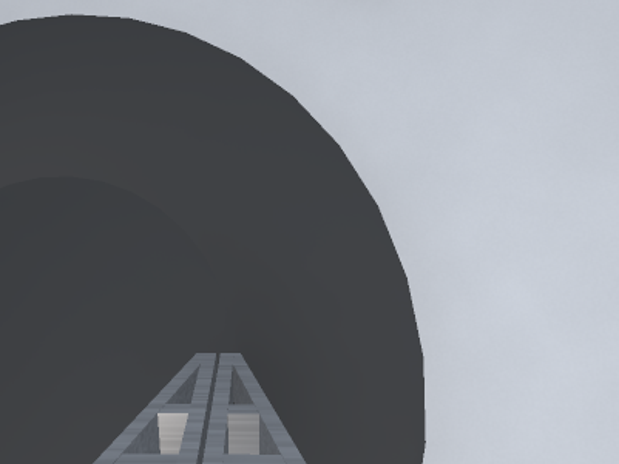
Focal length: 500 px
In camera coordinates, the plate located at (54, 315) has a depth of 13.8 cm.
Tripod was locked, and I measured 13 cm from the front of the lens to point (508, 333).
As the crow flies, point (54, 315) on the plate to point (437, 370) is 10.6 cm.
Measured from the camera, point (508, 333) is 13 cm away.
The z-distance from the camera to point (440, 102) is 14.5 cm.
